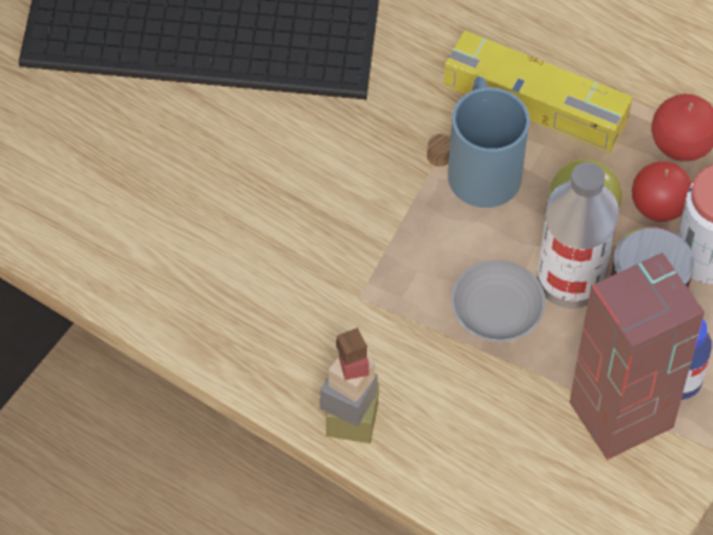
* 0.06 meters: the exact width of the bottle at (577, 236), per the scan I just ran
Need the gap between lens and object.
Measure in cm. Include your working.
Physical span: about 6.0 cm (your figure)
Edges: (544, 229), (612, 240)
Span in the image = sqrt((612 - 544)^2 + (240 - 229)^2) = 69 px
Focal length: about 2530 px
Distance from the camera = focal length * physical span / span in the image = 2530 * 6.0 / 69 = 220.0 cm
